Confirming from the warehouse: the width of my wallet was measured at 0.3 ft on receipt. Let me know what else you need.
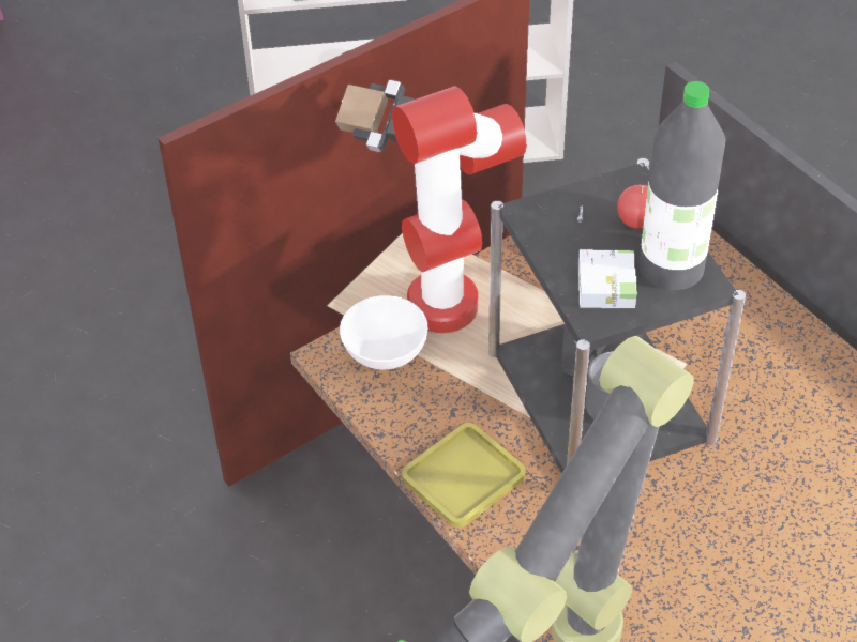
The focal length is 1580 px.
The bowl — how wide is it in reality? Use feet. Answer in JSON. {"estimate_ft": 0.4}
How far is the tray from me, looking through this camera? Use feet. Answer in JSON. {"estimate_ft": 7.6}
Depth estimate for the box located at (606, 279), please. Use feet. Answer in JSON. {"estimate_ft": 6.9}
